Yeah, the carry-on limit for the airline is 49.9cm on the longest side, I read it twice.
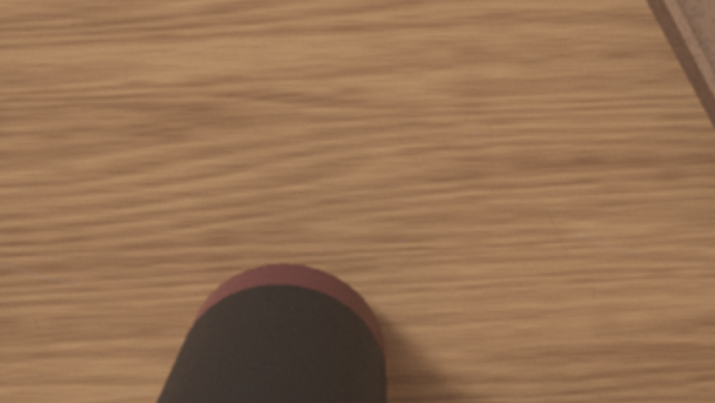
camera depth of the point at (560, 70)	22.4cm
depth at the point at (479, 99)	22.6cm
